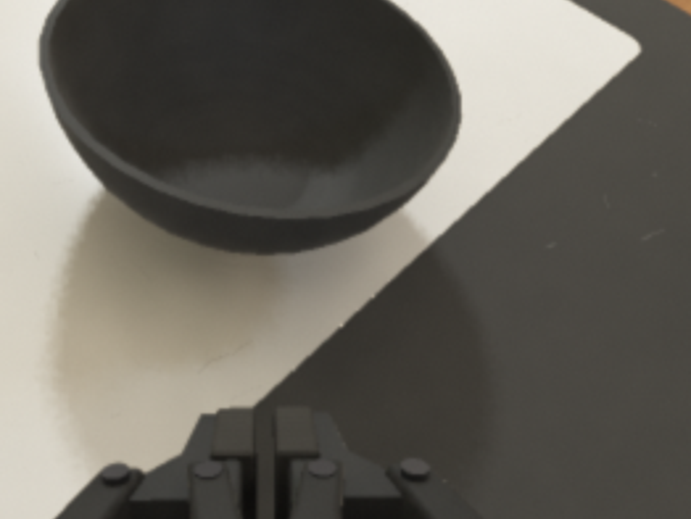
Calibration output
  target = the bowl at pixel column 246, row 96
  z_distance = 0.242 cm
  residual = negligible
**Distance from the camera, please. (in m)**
I think there's been a mix-up: it looks like 0.242 meters, not 0.242 cm.

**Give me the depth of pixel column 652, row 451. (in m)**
about 0.198 meters

